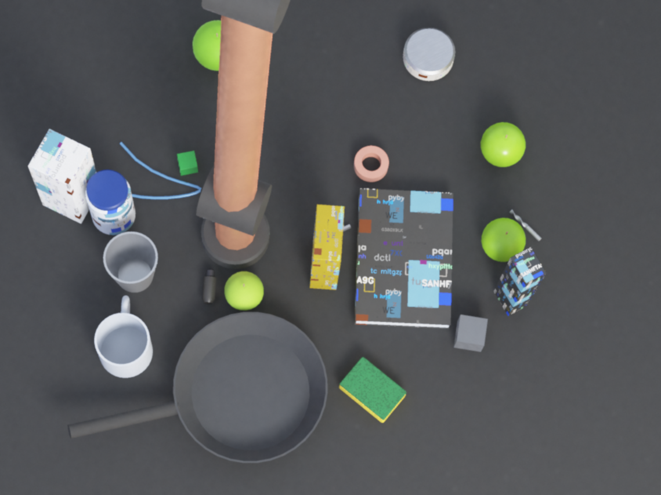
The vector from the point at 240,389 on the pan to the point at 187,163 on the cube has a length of 38 cm.
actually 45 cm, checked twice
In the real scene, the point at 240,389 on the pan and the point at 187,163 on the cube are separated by 45 cm, point to point.
